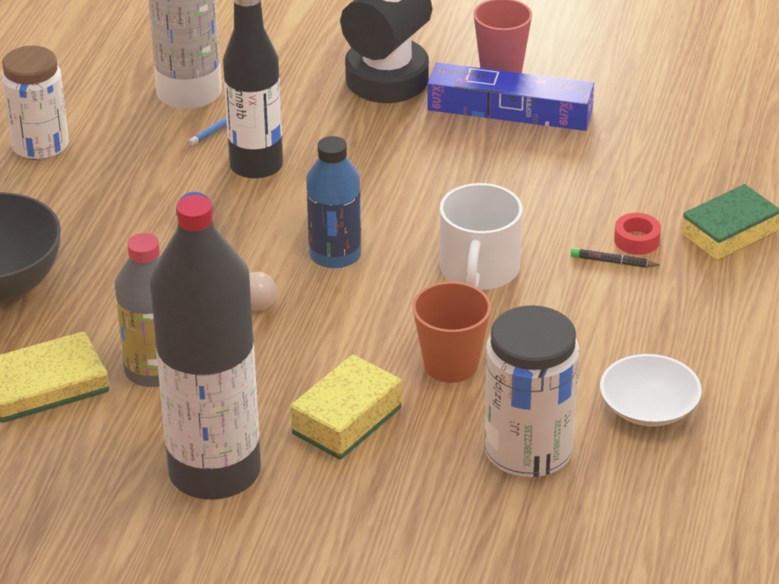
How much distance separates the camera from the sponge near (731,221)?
242 centimetres from the camera.
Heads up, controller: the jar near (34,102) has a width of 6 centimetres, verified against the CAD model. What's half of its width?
Going by the figure you gave, it's 3 centimetres.
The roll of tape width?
5 centimetres
